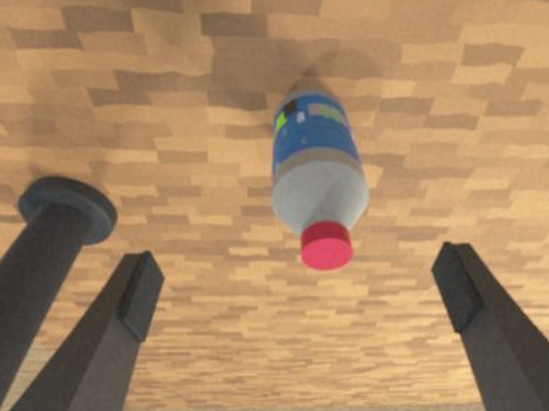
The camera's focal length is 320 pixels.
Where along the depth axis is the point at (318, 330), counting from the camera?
roughly 58 cm
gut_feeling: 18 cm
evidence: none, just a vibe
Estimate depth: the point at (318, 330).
roughly 58 cm
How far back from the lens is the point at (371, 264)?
roughly 44.3 cm
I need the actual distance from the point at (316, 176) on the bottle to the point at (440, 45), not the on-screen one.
roughly 15.8 cm
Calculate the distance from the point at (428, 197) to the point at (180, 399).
roughly 82 cm
